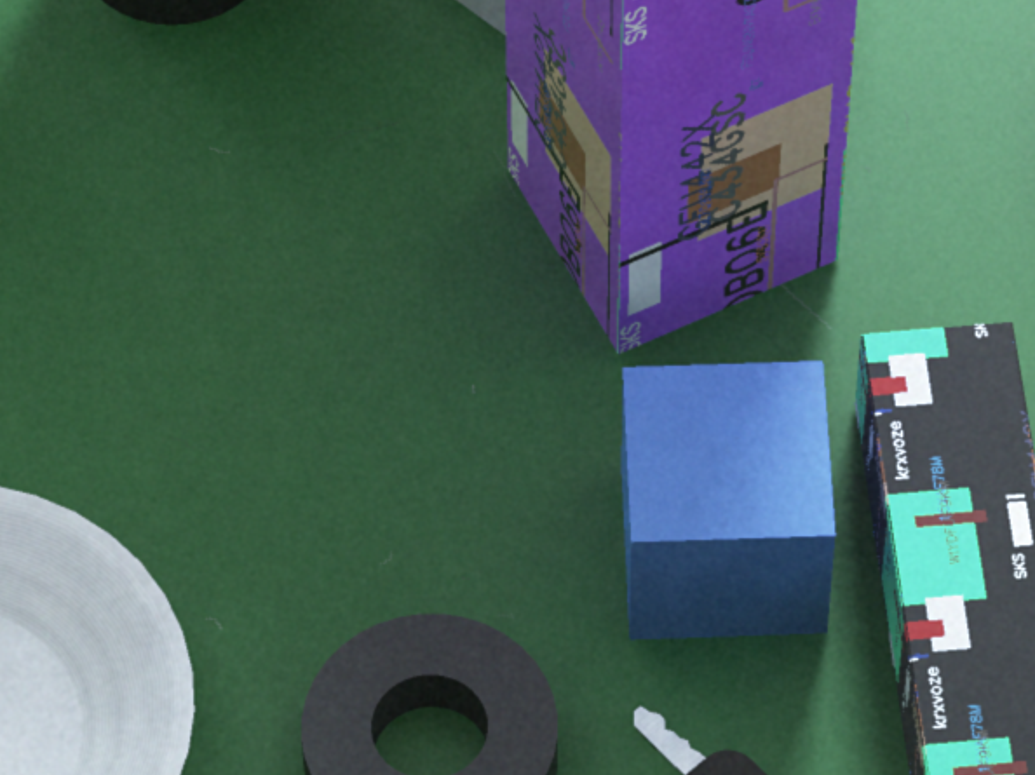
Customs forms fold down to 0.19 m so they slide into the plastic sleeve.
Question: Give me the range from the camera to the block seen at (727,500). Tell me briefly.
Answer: Somewhere near 1.52 m.

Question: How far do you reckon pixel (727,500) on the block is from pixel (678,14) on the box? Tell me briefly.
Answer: Straight line: 0.14 m.

